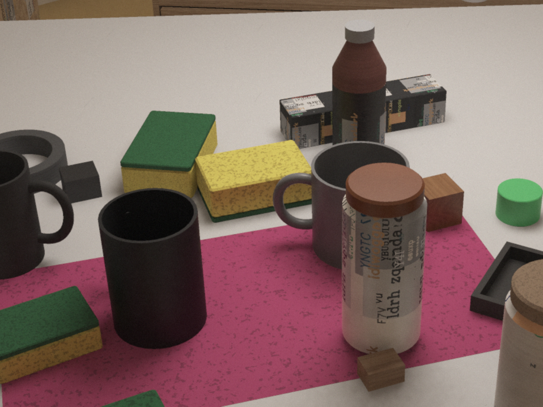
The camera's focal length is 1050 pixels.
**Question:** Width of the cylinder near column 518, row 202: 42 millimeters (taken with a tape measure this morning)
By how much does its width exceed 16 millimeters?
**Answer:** 26 millimeters.

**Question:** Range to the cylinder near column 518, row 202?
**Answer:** 1010 millimeters.

